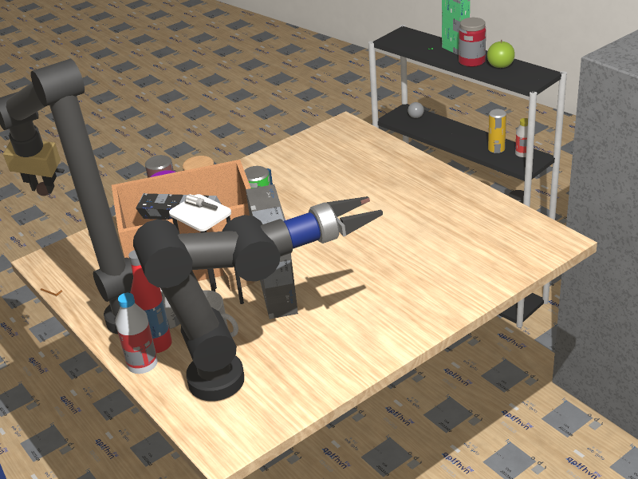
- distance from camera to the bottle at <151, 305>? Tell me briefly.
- The depth is 1.87 metres.
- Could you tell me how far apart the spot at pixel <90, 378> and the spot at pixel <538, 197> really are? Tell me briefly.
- My estimate is 1.89 metres.
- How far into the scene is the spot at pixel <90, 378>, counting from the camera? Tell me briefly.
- I'd estimate 3.18 metres.
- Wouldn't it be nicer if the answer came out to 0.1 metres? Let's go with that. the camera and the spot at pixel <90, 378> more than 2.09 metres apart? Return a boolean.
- true
